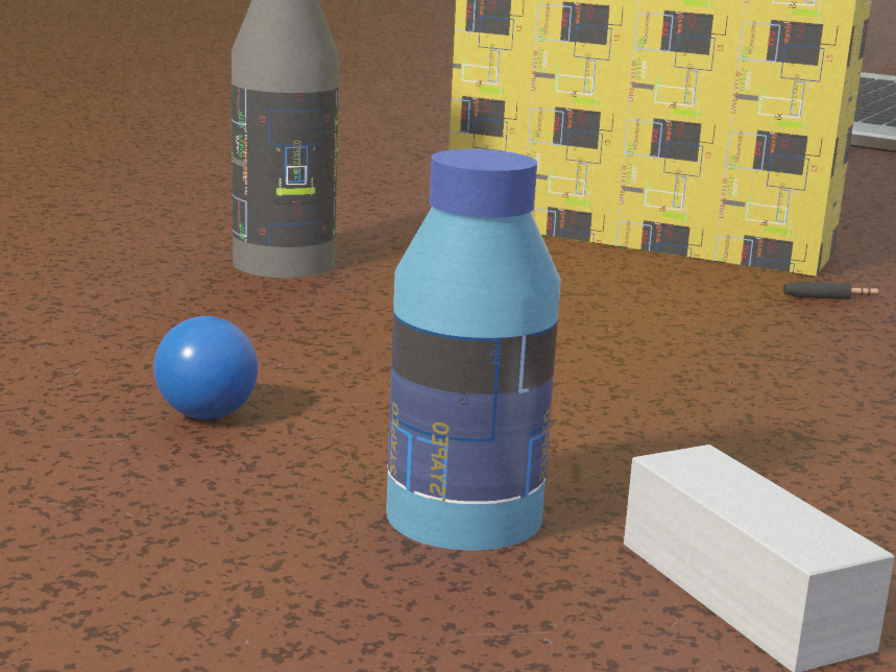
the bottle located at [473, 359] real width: 47 millimetres
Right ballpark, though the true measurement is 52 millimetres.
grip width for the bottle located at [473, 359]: 52 millimetres
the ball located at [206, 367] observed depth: 534 millimetres
